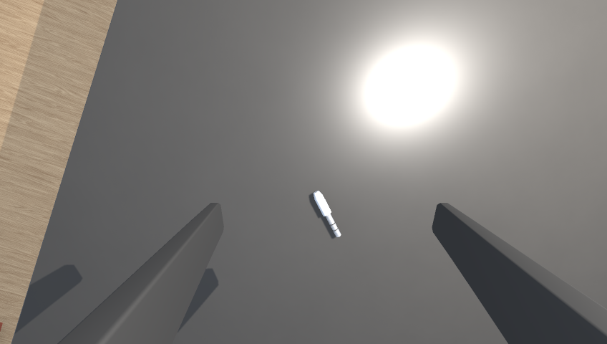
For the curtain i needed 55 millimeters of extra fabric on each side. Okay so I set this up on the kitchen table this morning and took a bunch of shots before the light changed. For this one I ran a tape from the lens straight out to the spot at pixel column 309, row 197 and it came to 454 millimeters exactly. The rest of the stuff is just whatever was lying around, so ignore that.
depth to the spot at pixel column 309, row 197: 454 millimeters.
